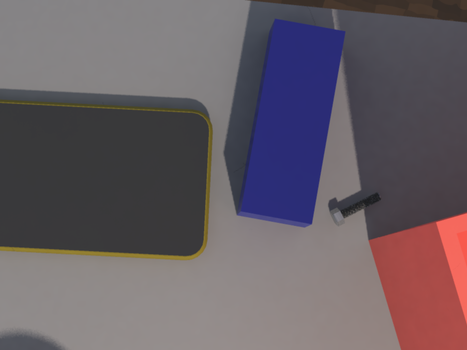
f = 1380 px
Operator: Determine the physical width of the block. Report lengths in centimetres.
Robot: 3.7 centimeters
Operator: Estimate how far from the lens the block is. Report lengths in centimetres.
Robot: 68.7 centimeters
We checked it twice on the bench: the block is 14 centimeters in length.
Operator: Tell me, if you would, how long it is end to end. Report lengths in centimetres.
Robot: 14 centimeters
